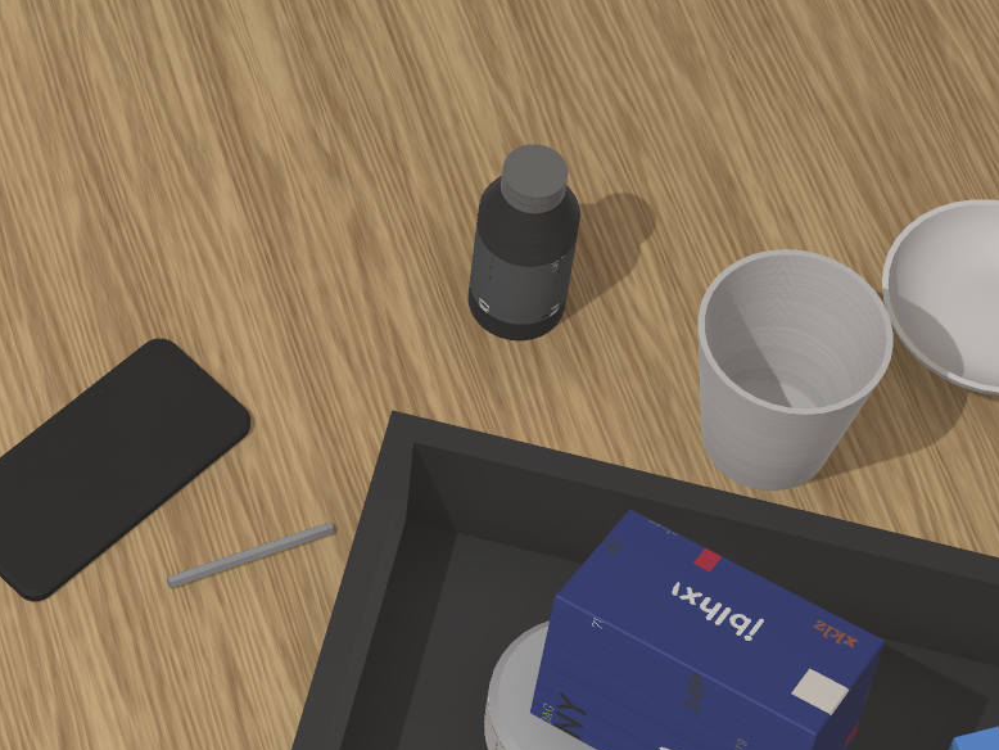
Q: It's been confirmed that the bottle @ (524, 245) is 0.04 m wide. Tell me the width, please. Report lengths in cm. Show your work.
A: Real span: about 4.0 cm (given)
Answer: 4.0 cm
